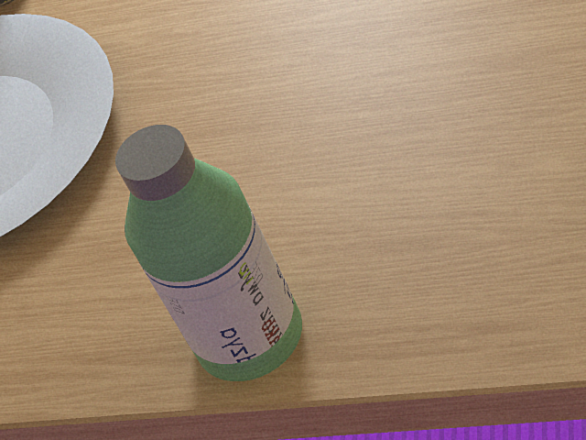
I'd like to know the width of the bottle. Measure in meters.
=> 0.052 meters
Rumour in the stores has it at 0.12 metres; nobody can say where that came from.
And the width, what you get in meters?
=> 0.052 meters
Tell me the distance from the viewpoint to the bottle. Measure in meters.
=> 0.605 meters
